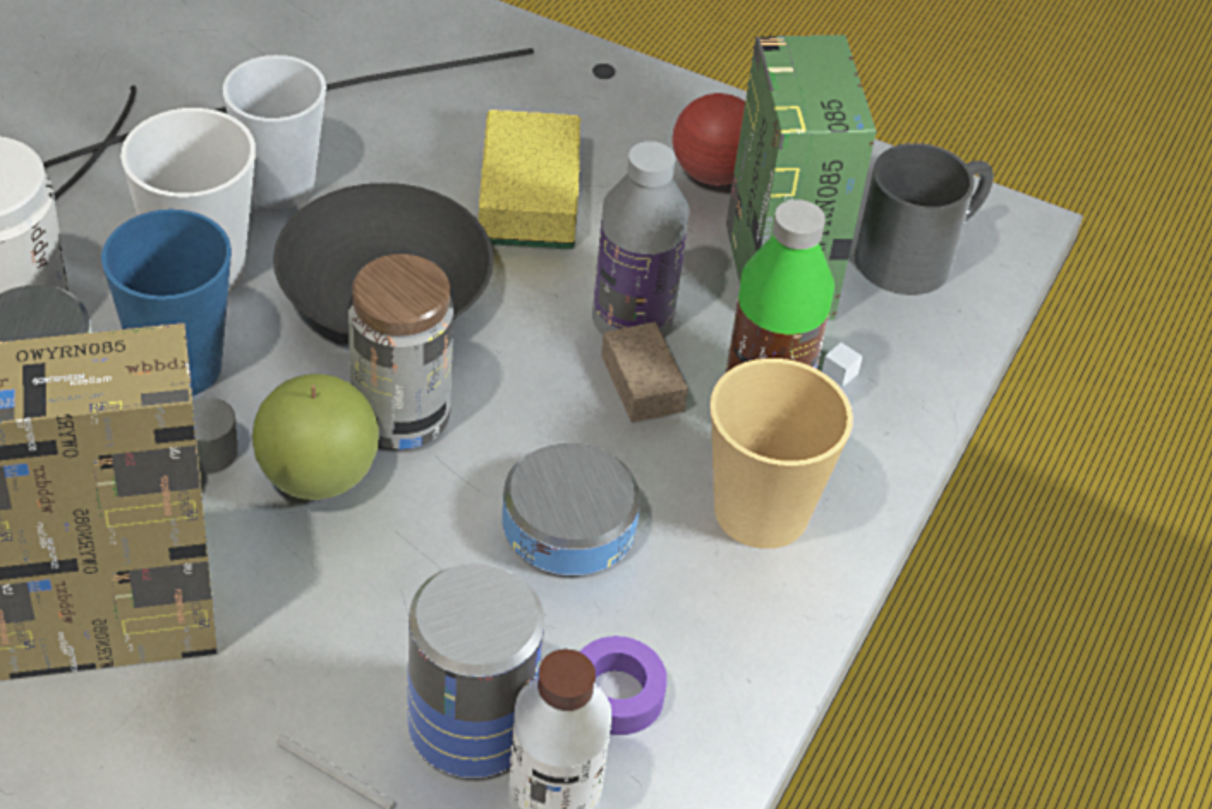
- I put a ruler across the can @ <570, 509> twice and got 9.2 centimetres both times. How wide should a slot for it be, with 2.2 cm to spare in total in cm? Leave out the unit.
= 11.4
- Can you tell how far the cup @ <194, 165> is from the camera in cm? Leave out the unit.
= 158
